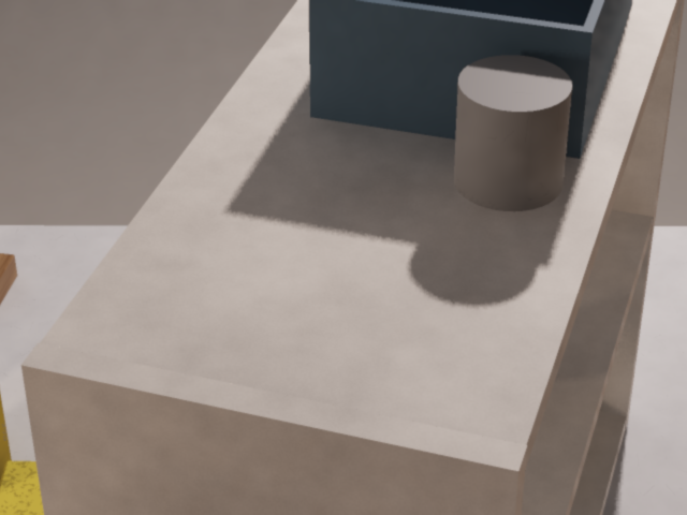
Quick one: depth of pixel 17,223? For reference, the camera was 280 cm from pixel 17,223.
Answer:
280 cm
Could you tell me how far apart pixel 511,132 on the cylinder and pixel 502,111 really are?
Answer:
about 1.2 cm
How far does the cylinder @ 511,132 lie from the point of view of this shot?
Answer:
about 77 cm
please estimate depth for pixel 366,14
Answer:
about 82.4 cm
